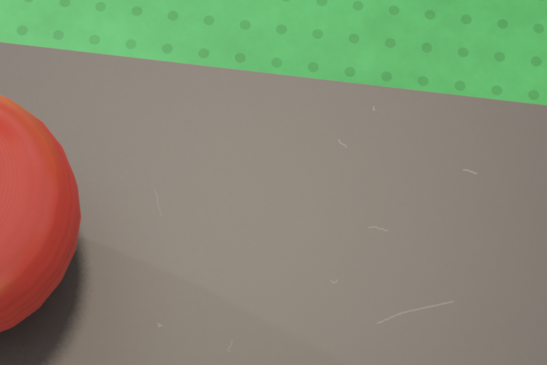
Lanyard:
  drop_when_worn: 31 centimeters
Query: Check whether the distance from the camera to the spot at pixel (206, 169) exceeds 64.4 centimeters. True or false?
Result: false
